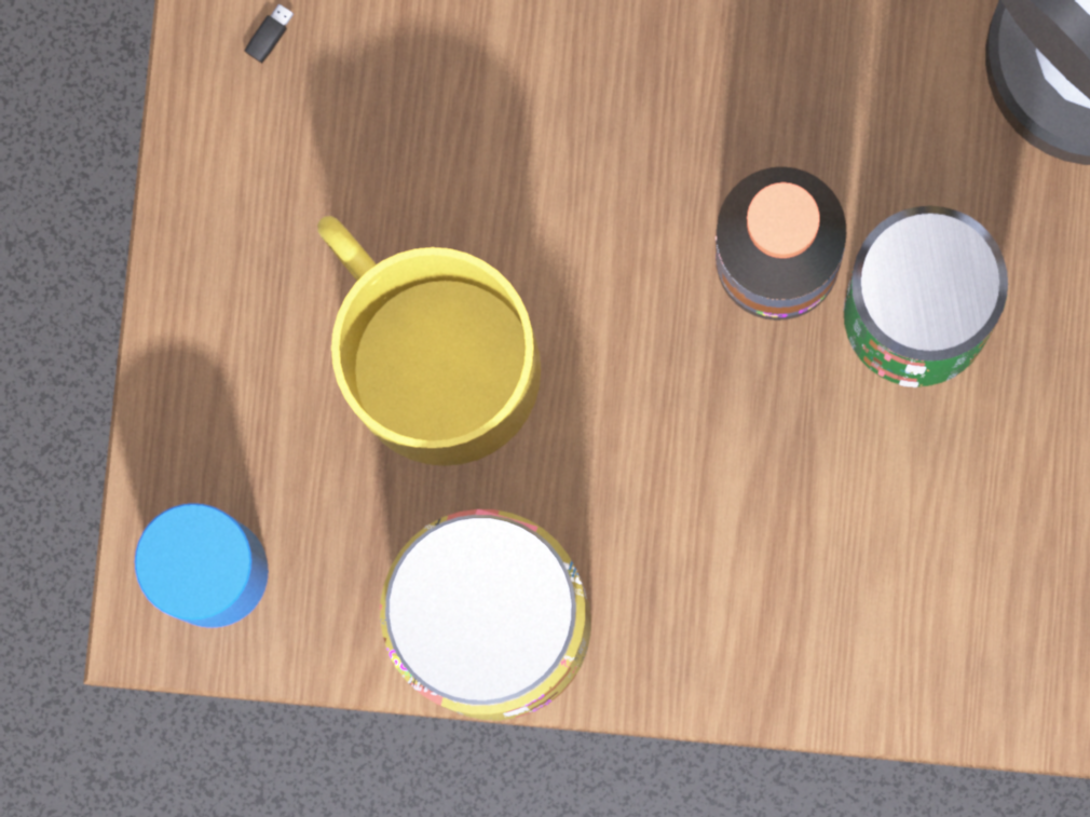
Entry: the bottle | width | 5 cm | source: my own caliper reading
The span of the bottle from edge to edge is 5 cm.
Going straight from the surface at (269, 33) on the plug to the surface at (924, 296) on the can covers 31 cm.
